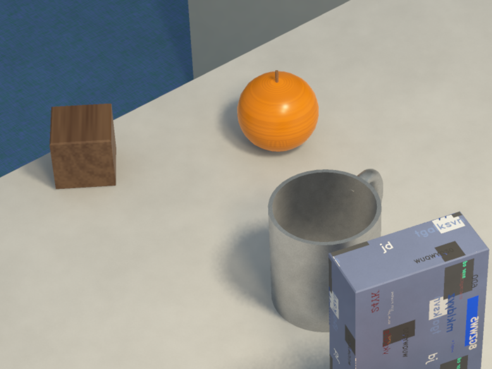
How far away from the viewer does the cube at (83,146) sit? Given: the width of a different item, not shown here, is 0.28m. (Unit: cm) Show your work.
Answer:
True size ≈ 4.8 cm
Edges: (50, 148), (115, 144)
Size in pixels = √((115 − 50)² + (148 − 144)²) = 65 px
Focal length ≈ 1840 px
Depth = focal length × true size ÷ size in pixels = 1840 × 4.8 ÷ 65 = 135.9 cm
